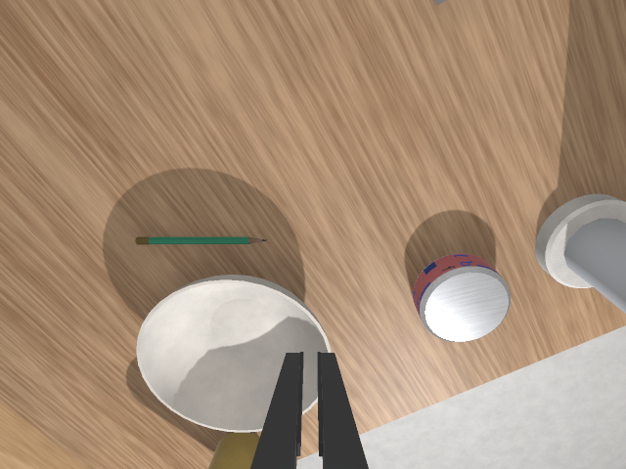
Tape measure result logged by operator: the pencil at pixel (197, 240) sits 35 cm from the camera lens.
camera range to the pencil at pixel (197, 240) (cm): 35
